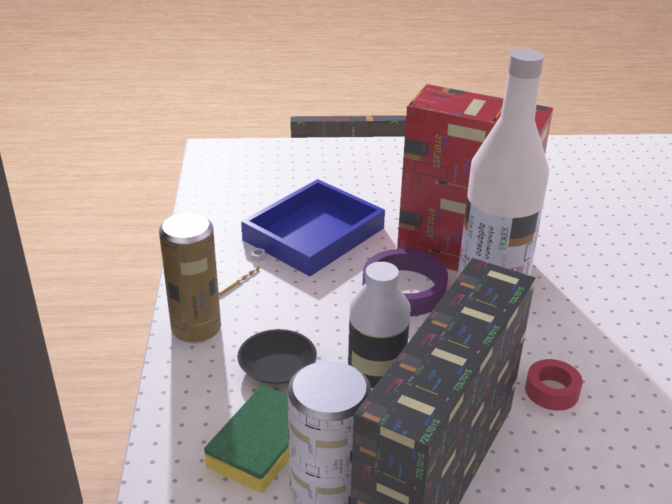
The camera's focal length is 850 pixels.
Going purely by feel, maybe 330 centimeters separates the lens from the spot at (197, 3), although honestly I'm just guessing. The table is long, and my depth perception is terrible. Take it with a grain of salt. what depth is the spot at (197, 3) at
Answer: 428.6 centimeters.
